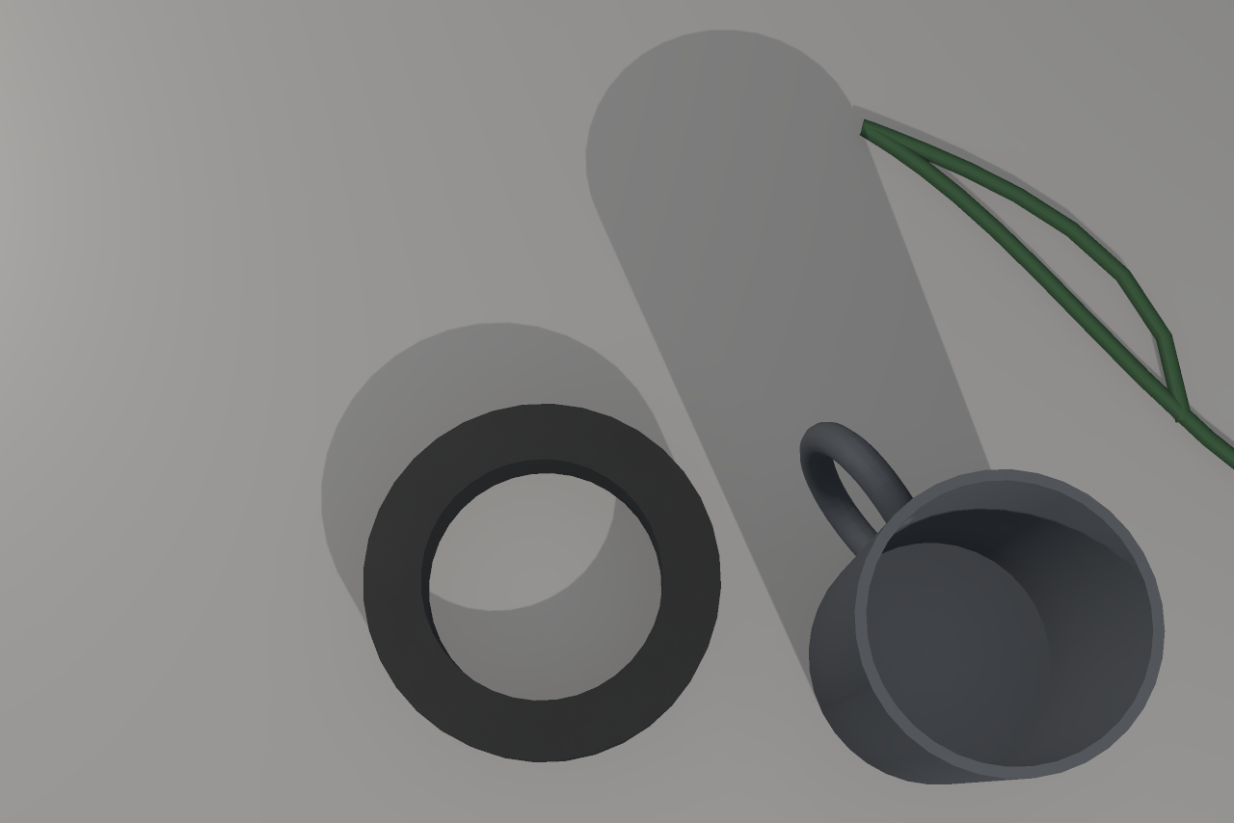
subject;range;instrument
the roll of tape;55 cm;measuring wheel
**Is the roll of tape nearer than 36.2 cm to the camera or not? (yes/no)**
no

